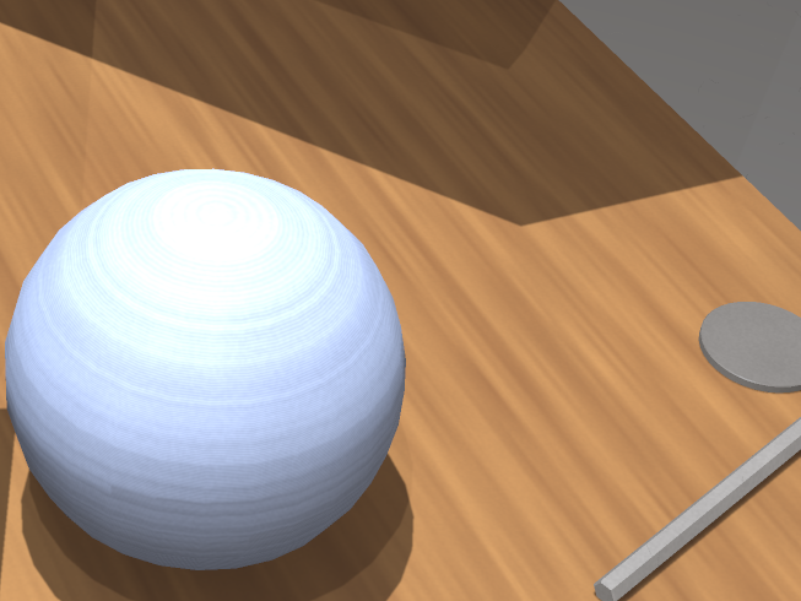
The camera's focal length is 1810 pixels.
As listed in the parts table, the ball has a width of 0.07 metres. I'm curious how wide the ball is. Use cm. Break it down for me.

Real span ≈ 7.0 cm (given)
There's nothing to calculate: the width is 7.0 cm.
